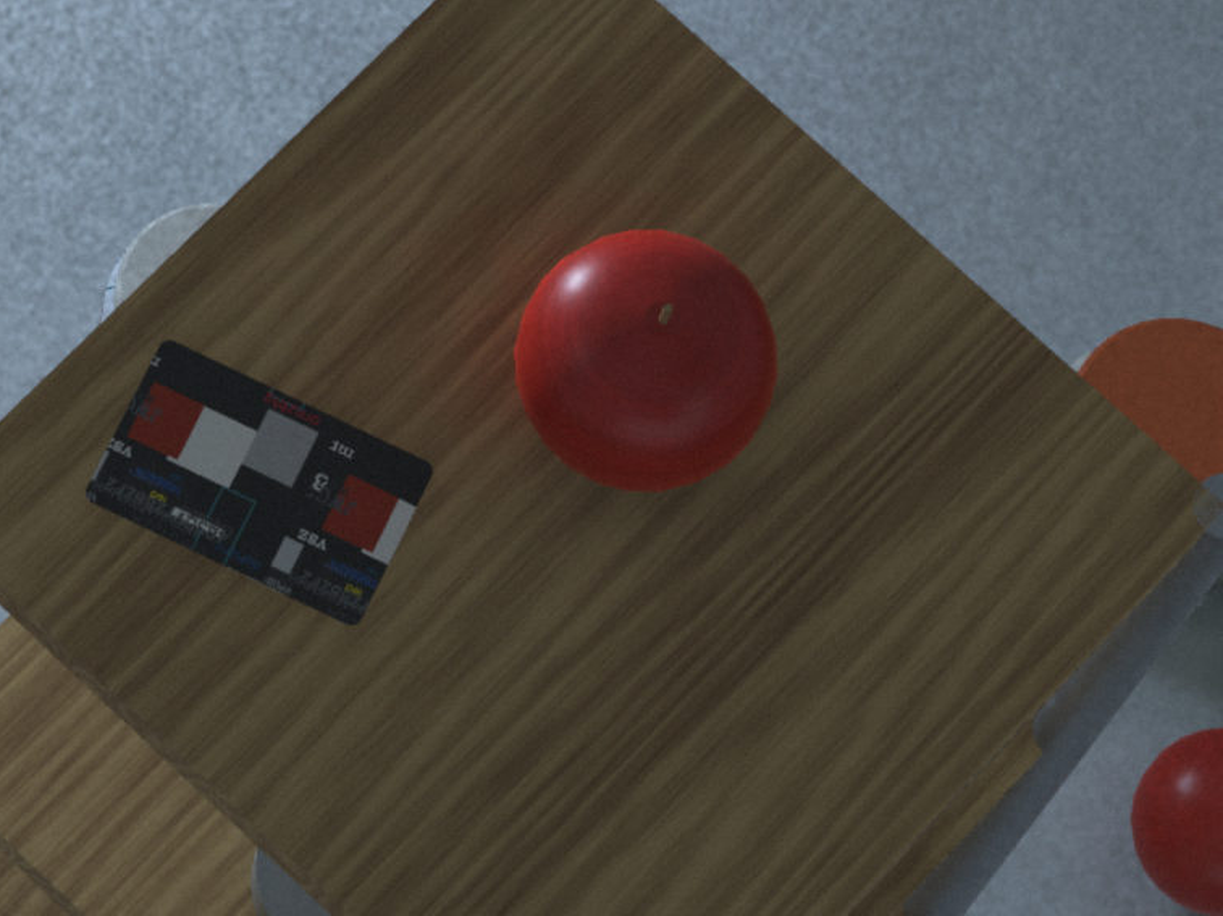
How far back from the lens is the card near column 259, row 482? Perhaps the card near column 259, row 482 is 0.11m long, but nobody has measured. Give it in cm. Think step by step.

Actual span ≈ 8.5 cm
Endpoints: (124, 417), (395, 546)
Span in the image = sqrt((395 - 124)^2 + (546 - 417)^2) = 300 px
Focal length ≈ 6260 px
Depth = focal length * actual span / span in the image = 6260 * 8.5 / 300 = 177.4 cm
